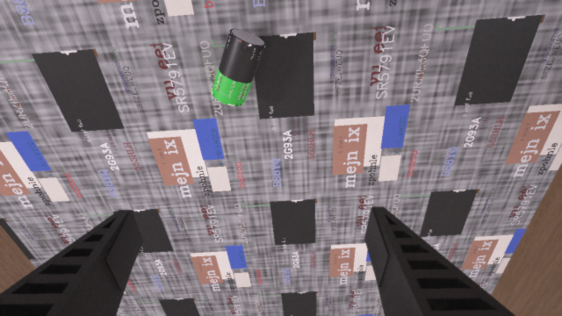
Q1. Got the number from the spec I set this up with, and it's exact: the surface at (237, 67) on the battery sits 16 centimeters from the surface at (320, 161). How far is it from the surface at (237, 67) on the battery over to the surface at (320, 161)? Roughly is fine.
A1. 16 centimeters

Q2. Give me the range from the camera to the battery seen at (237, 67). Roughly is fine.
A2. 29 centimeters

